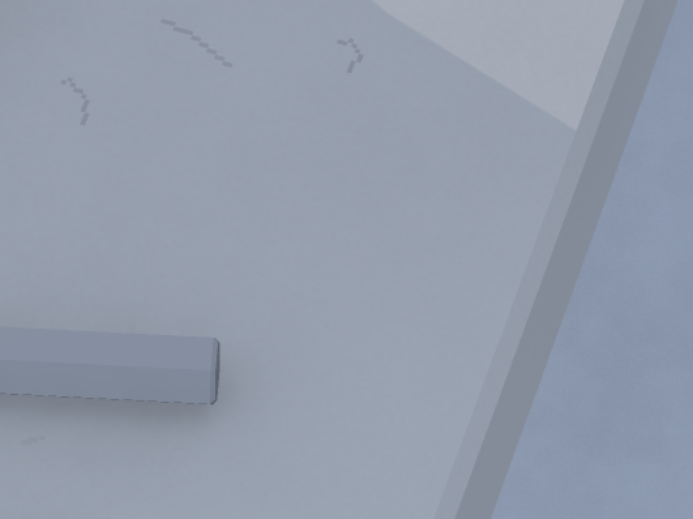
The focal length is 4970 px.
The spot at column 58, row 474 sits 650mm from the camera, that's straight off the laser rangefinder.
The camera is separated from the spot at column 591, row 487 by 1864mm.
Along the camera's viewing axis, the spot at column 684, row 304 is 1908mm out.
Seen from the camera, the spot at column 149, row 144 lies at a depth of 678mm.
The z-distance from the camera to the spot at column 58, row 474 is 650mm.
